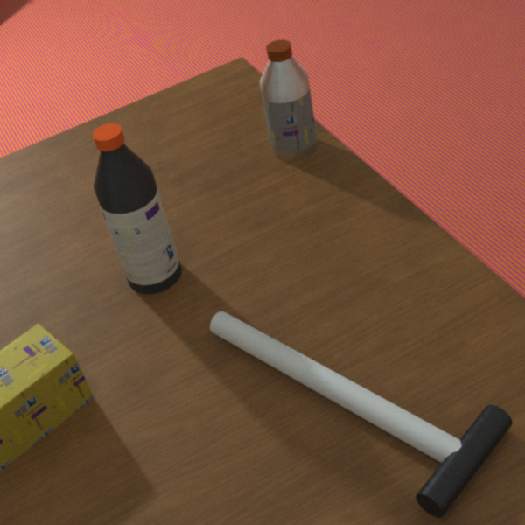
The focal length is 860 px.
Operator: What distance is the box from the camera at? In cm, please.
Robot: 80.6 centimeters or so.
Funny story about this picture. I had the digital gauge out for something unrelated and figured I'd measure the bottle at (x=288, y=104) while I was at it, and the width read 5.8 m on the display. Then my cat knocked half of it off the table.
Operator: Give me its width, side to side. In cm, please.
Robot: It looks closer to 5.8 centimeters, so I'd double-check that 5.8 m.
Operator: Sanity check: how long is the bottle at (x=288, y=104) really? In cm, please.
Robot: Roughly 15.6 centimeters at its longest.
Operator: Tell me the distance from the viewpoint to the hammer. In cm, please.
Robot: I'd estimate 77.4 centimeters.
